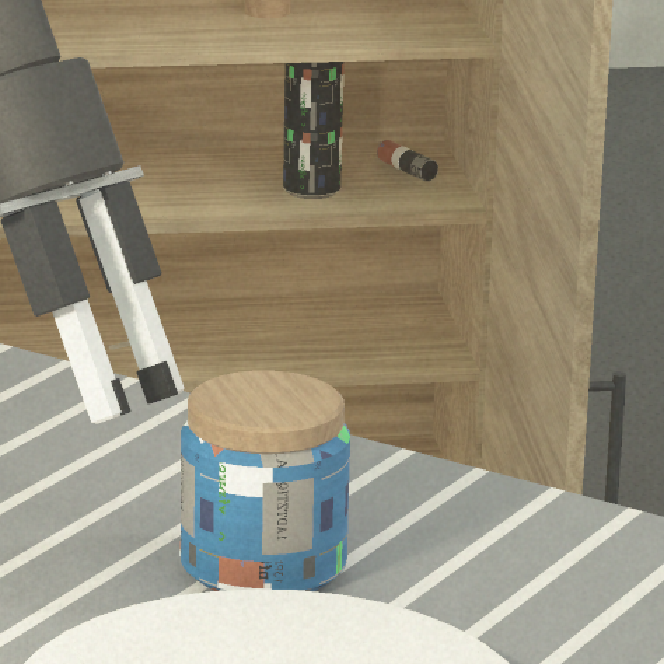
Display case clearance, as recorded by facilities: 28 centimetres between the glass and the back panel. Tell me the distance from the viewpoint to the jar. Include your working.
True span ≈ 8.7 cm
Edge pixels: (181, 480), (348, 480)
Span in the image = 348 - 181 = 167 px
Focal length ≈ 3080 px
Depth = focal length × true span / span in the image = 3080 × 8.7 / 167 = 160.5 cm
